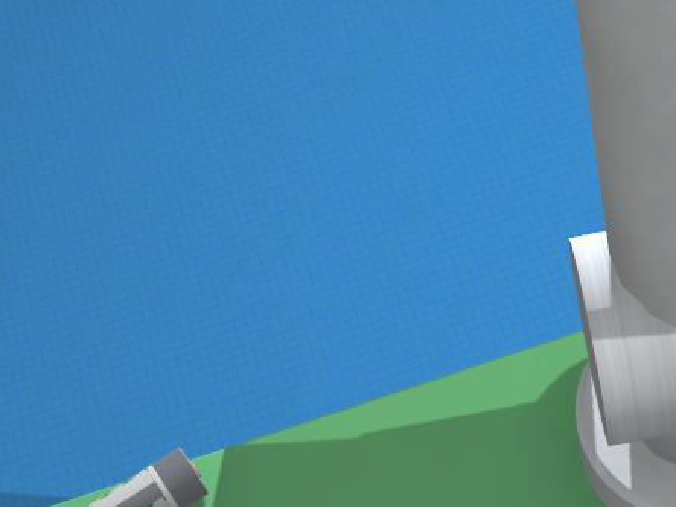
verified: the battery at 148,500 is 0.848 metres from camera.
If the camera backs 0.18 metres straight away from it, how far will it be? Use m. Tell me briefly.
That would be 1.028 metres.
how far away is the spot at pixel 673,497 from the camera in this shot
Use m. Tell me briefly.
The depth of the spot at pixel 673,497 is 0.795 metres.
